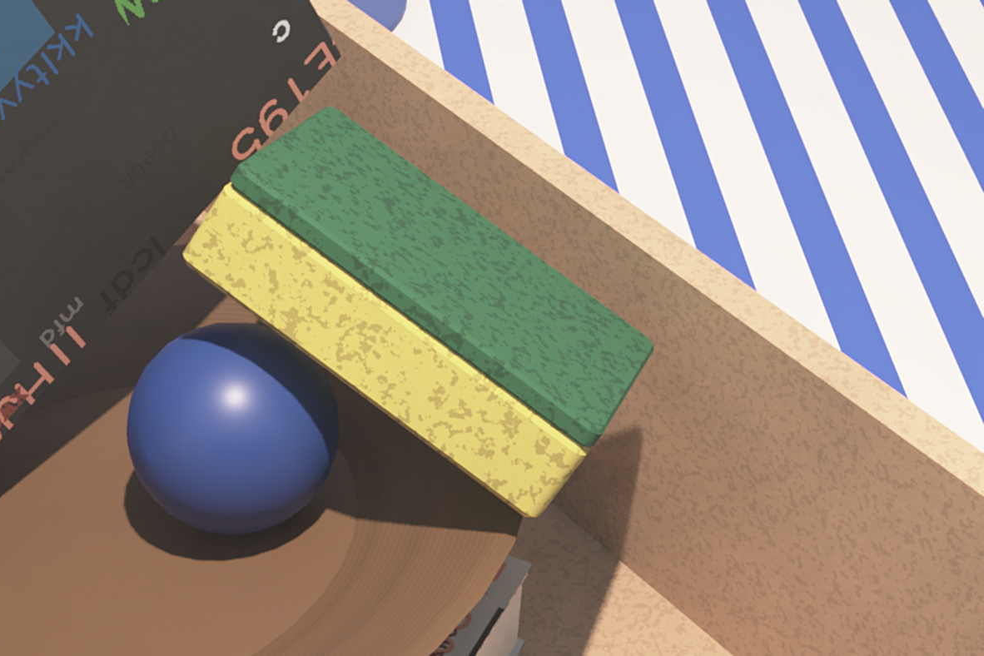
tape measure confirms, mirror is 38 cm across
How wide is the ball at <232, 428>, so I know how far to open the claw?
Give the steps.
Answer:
Distance from the camera: about 59.6 cm
Edge pixels: (147, 366), (316, 492)
Span in the image = sqrt((316 - 147)^2 + (492 - 366)^2) = 211 px
Focal length: about 2290 px
Real span = distance from the camera * span in the image / focal length = 59.6 * 211 / 2290 = 5.5 cm
